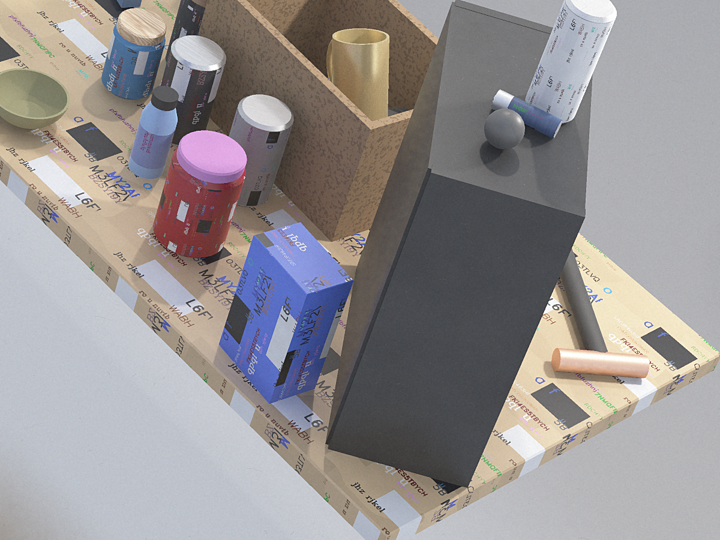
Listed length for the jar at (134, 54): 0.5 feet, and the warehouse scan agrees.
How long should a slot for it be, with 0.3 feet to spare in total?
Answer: That comes to 0.8 feet.
